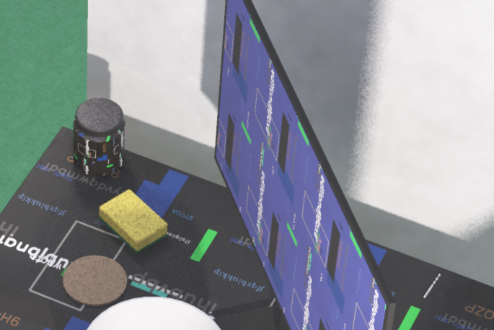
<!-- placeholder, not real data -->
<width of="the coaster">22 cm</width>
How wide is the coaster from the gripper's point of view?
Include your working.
Depth ≈ 342.6 cm
Edge pixels: (63, 280), (126, 280)
Span in the image = 126 - 63 = 63 px
Focal length ≈ 2370 px
Actual span = depth · span in the image / focal length = 342.6 · 63 / 2370 = 9.1 cm
